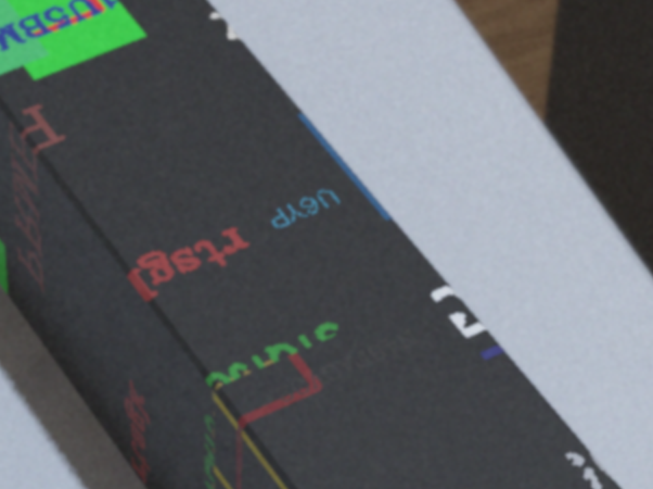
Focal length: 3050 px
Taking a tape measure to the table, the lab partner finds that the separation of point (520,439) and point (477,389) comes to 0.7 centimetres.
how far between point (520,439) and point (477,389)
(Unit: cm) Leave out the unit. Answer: 0.7
